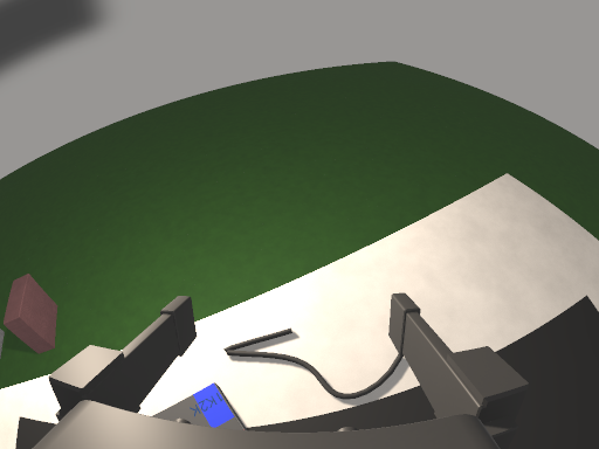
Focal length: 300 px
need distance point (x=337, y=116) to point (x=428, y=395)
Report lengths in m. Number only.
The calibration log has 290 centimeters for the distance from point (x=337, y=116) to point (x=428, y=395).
2.9

